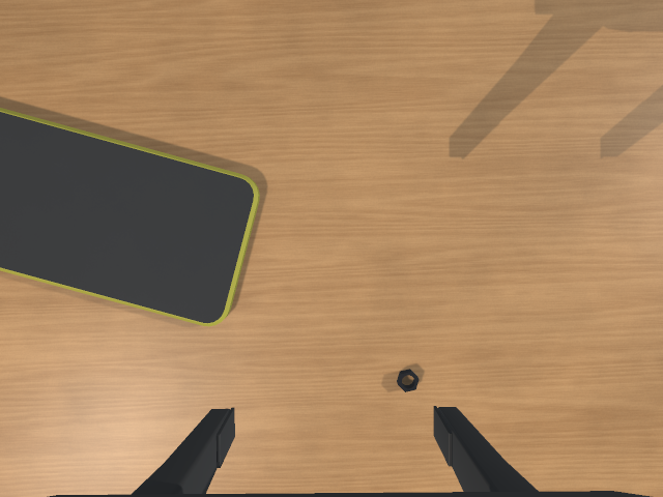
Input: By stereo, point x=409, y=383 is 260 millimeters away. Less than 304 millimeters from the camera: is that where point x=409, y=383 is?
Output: Yep.
